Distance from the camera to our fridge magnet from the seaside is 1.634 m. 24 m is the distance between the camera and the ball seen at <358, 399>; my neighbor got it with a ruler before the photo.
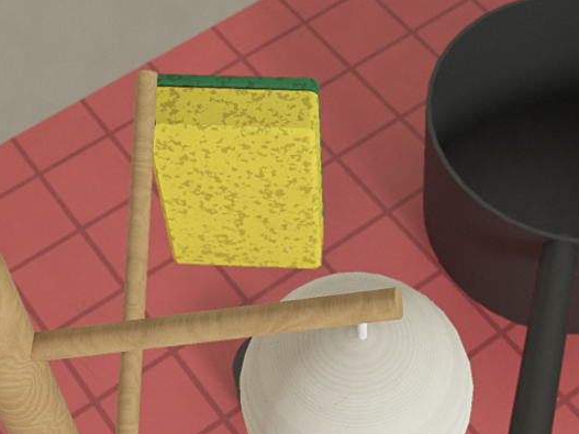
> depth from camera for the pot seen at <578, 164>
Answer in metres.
0.9 m
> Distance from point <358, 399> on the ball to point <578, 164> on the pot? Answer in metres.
0.65 m
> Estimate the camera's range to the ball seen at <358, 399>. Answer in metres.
24 m can't be right. It looks like about 0.284 m.
